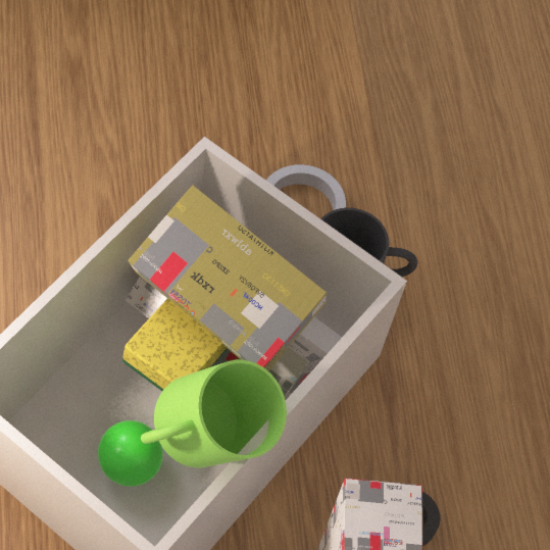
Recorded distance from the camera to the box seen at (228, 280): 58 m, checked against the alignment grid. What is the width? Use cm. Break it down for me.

58 m can't be right, so I'll go by the picture.
Distance ≈ 138.4 cm
Edges: (195, 320), (260, 240)
Apparent span = sqrt((260 - 195)^2 + (320 - 240)^2) = 103 px
Focal length ≈ 1430 px
Physical span = distance * apparent span / focal length = 138.4 * 103 / 1430 = 10.0 cm
